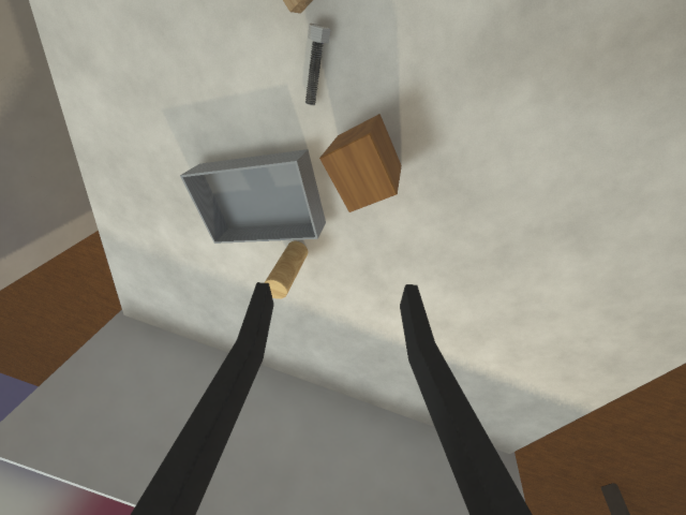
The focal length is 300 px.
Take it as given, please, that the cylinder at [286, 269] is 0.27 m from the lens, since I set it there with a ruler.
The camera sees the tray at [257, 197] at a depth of 0.28 m.
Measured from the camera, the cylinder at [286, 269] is 0.27 m away.
